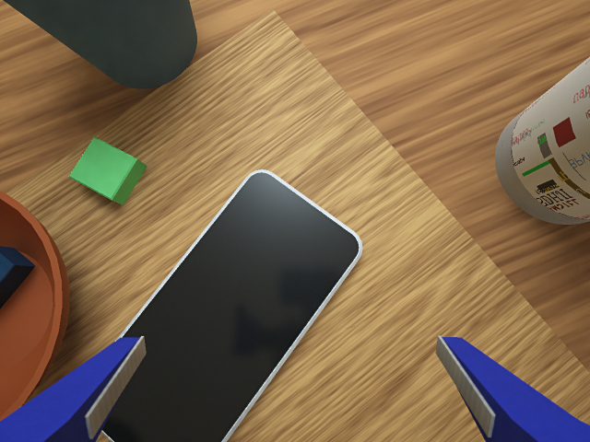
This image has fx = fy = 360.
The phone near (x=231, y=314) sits 6.6 inches from the camera.
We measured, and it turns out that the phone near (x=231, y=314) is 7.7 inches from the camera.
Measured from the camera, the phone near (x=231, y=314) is 7.7 inches away.
